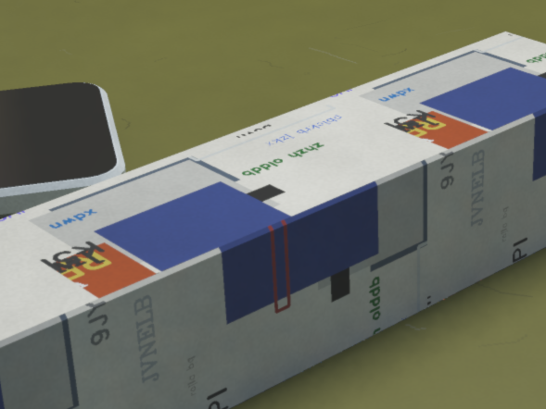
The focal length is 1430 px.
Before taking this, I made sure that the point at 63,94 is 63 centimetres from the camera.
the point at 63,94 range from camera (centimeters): 63
